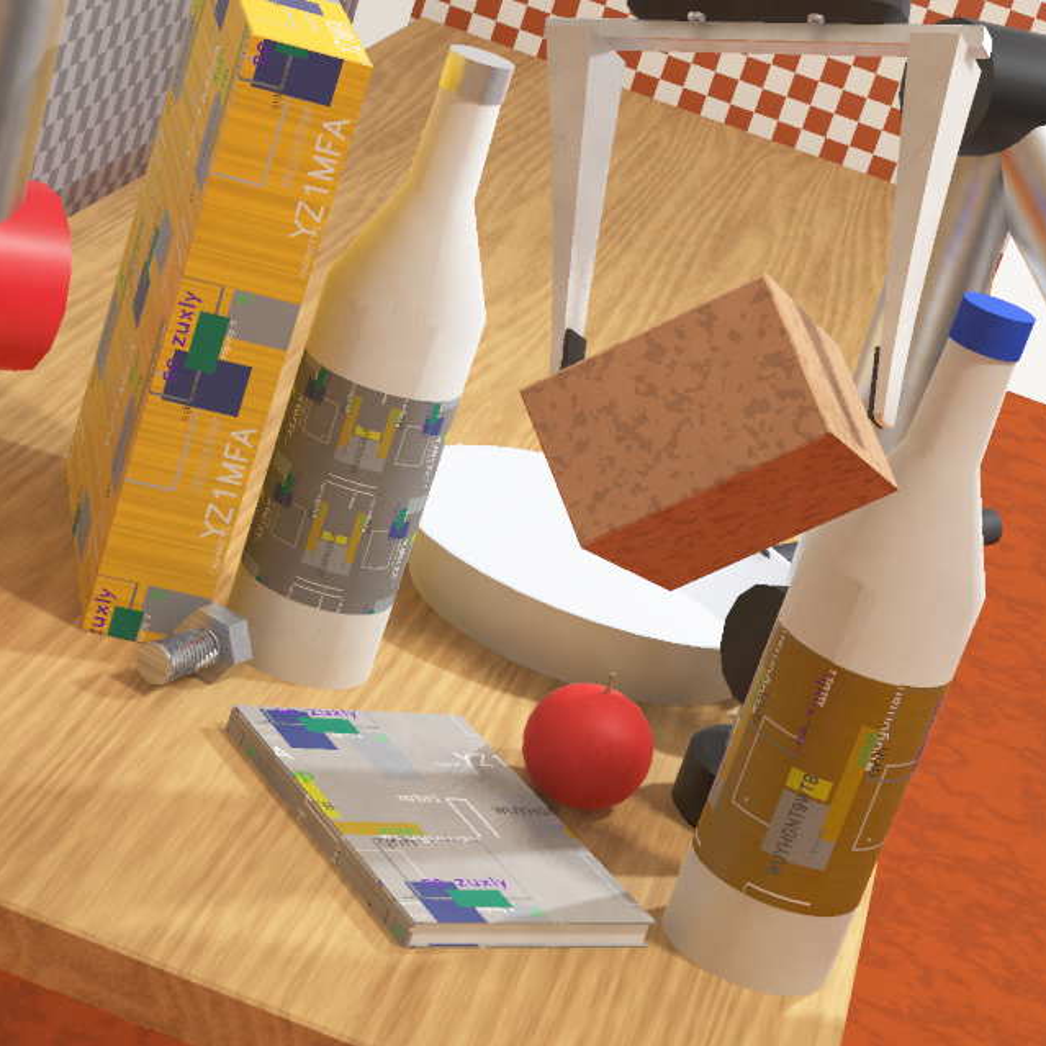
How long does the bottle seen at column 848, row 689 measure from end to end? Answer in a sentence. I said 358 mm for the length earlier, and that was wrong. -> The overall length of the bottle seen at column 848, row 689 works out to 305 mm.
